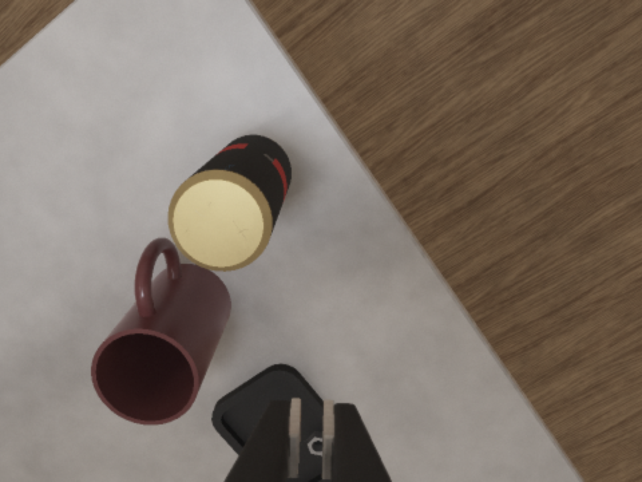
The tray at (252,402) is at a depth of 0.472 m.
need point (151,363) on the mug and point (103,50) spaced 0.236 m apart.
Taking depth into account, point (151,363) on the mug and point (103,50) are 0.218 m apart.
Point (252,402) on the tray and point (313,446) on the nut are 0.062 m apart.
